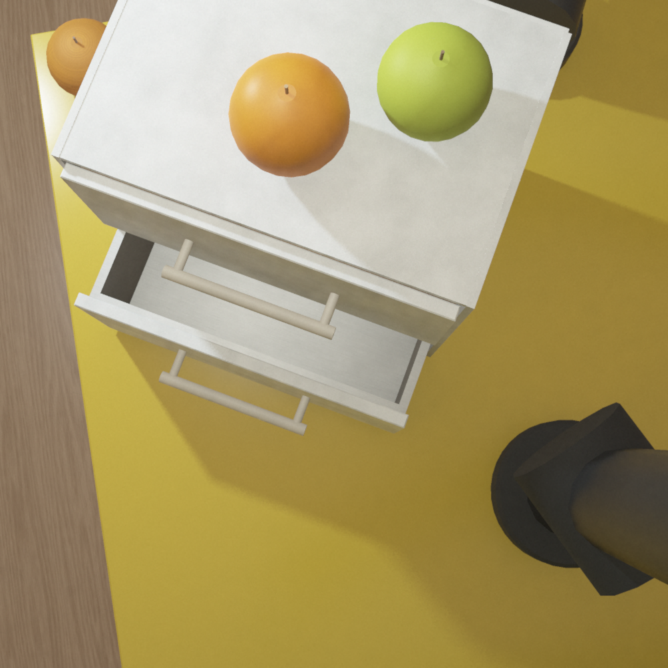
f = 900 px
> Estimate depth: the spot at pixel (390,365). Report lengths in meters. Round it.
The camera is separated from the spot at pixel (390,365) by 0.92 m.
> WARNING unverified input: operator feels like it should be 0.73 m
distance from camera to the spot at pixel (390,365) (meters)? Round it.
Along the camera's viewing axis, the spot at pixel (390,365) is 0.92 m out.
